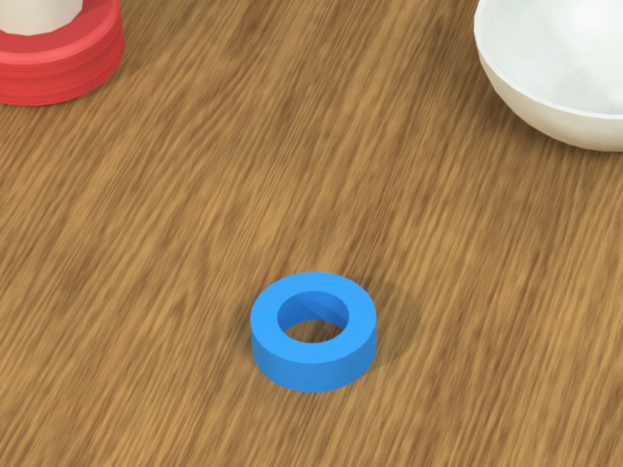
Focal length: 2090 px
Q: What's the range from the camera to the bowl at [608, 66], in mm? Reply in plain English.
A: 1066 millimeters from the camera.
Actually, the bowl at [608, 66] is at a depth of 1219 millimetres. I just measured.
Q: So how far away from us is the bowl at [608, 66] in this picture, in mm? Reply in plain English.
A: That's 1219 millimeters.
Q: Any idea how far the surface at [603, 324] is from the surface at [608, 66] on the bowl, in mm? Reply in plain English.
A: It comes to 202 millimeters.
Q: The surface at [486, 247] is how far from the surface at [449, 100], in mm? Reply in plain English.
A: 122 millimeters
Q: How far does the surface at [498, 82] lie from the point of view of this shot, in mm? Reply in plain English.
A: It's 1141 millimeters away.
